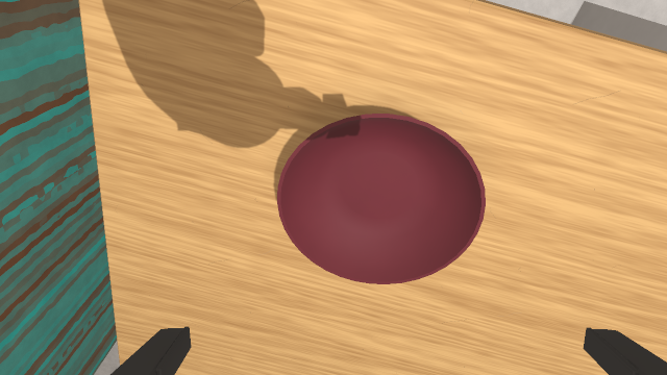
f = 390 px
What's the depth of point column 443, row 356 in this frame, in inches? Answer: ~18in
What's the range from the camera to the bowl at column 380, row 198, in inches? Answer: ~13.6in
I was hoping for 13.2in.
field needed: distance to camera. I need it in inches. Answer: ~13.6in
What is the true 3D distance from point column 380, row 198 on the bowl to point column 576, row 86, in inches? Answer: ~6.7in
